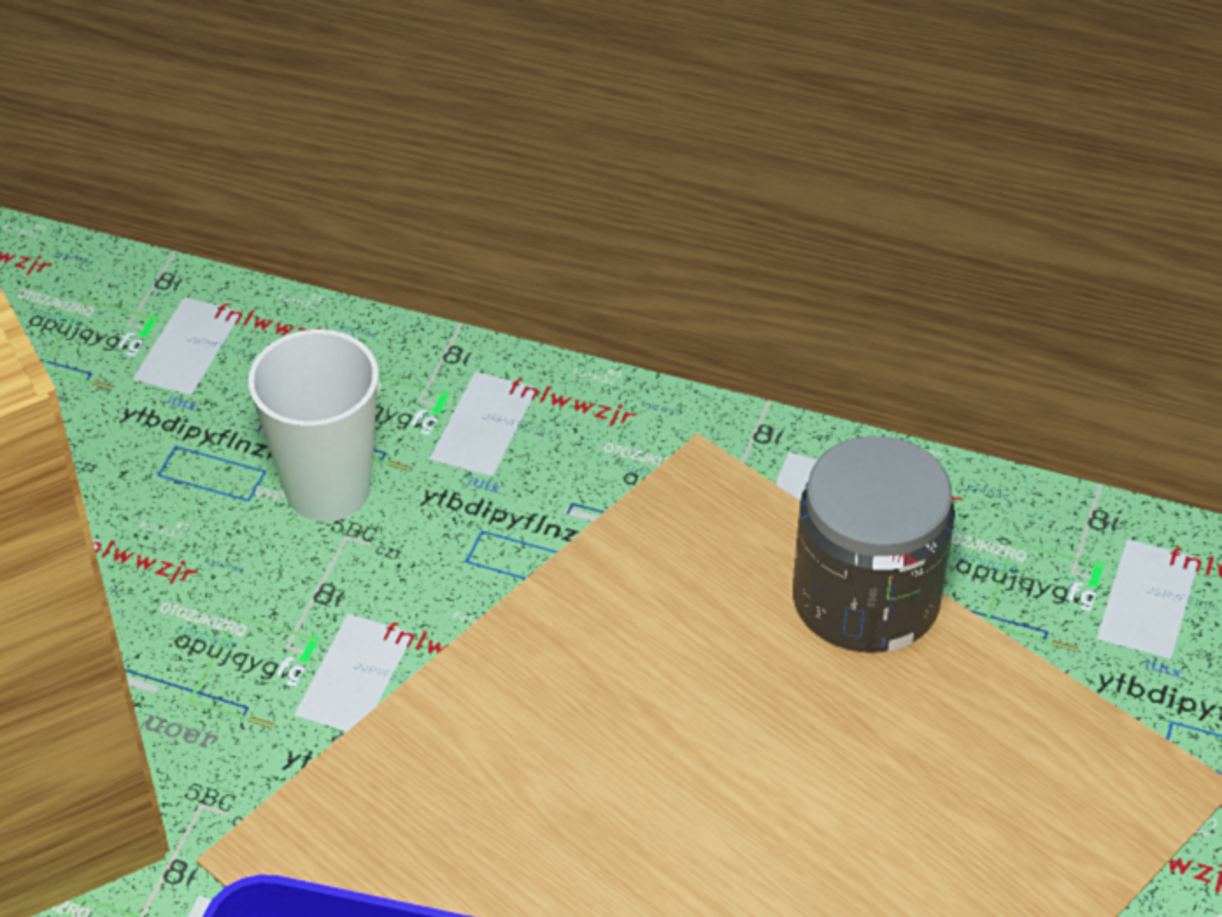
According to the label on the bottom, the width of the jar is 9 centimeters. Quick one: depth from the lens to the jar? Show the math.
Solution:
Physical span = 9.0 cm (as stated)
Opposite edges: (796, 534), (949, 553)
Span in the image = √((949 − 796)² + (553 − 534)²) = 154 px
Focal length ≈ 2560 px
Depth = focal length × physical span / span in the image = 2560 × 9.0 / 154 = 149.6 cm
